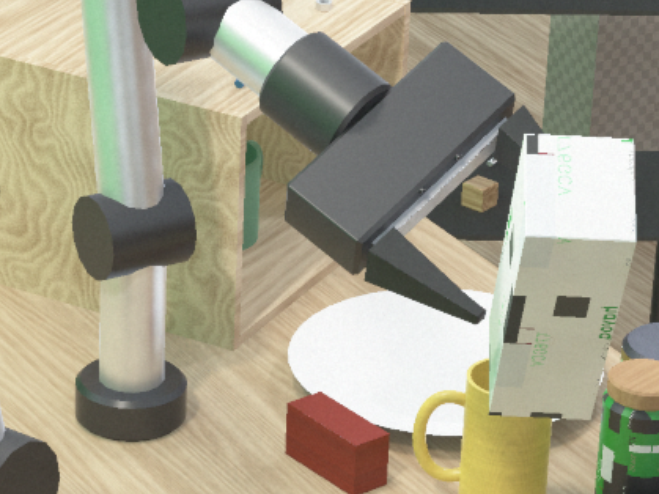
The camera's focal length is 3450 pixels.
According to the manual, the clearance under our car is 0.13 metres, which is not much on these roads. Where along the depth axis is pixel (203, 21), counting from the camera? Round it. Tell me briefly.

About 2.2 metres.

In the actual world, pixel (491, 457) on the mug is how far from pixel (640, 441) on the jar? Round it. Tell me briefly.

Close to 0.1 metres.

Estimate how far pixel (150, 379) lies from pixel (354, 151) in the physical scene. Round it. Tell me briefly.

I'd say 0.5 metres.

